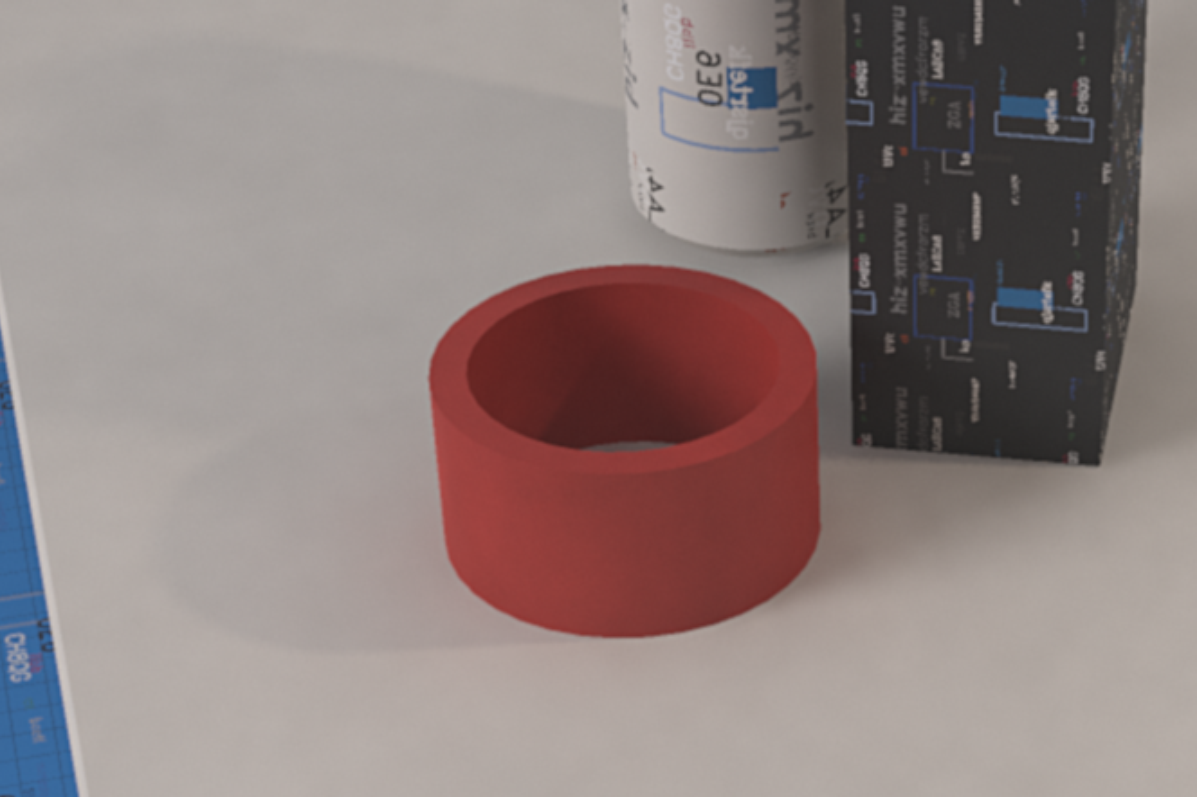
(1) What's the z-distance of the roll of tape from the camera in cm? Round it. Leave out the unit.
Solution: 87
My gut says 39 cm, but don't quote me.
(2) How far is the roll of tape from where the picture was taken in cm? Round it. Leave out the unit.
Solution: 87
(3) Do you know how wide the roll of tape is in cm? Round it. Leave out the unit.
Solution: 9
